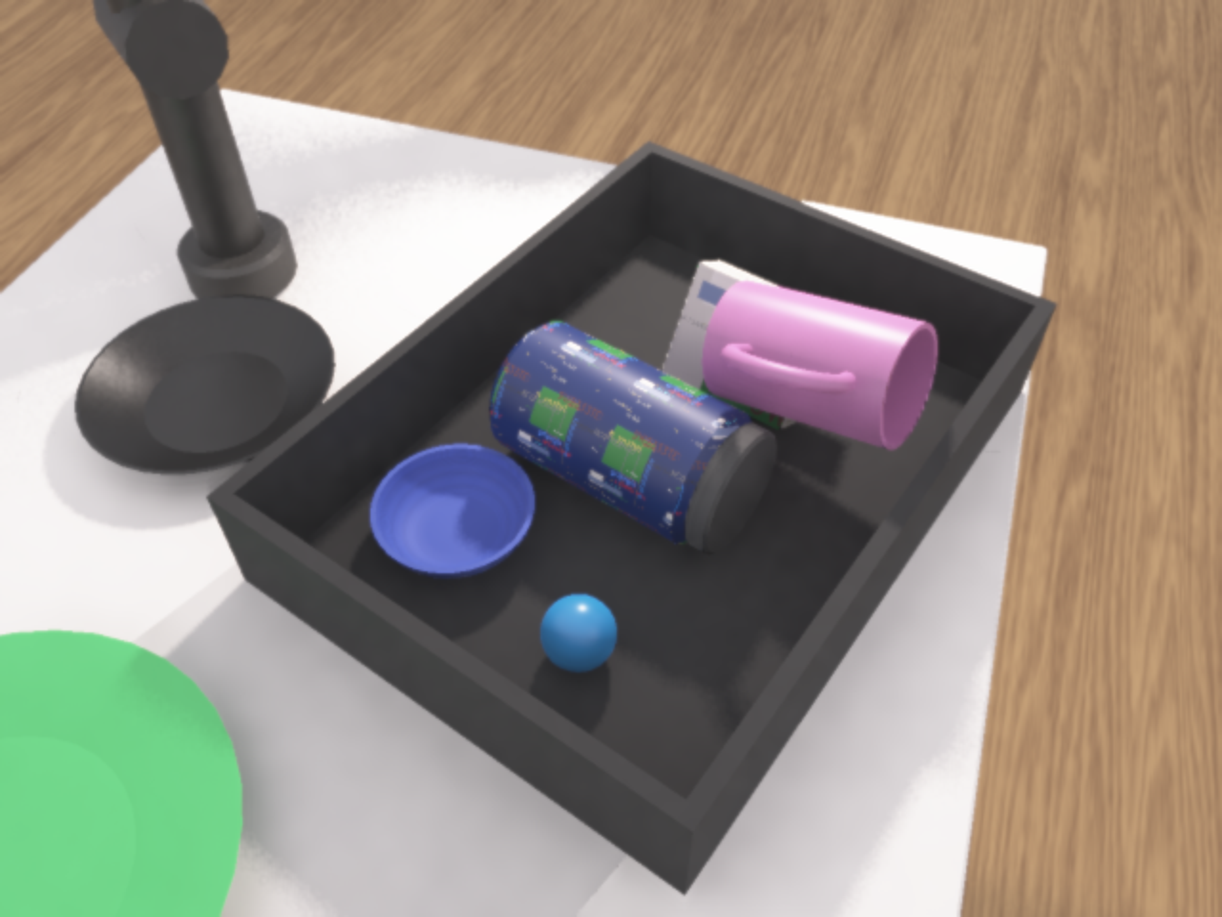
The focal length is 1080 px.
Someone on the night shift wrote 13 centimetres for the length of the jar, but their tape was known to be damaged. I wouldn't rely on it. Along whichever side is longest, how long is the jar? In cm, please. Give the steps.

Distance from the camera ≈ 61.3 cm
Opposite edges: (498, 372), (758, 502)
Size in pixels = √((758 − 498)² + (502 − 372)²) = 291 px
True size = distance from the camera × size in pixels ÷ focal length = 61.3 × 291 ÷ 1080 = 16.5 cm
